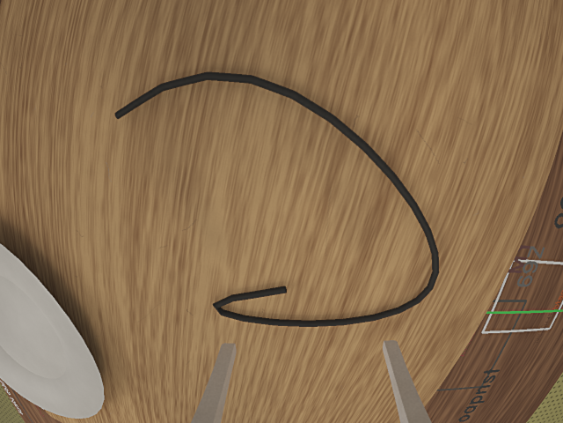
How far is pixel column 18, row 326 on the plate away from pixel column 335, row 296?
Roughly 251 mm
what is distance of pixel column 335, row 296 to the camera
Roughly 171 mm
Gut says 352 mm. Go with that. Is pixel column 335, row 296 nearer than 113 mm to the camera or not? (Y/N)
N
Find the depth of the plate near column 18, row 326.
Roughly 202 mm
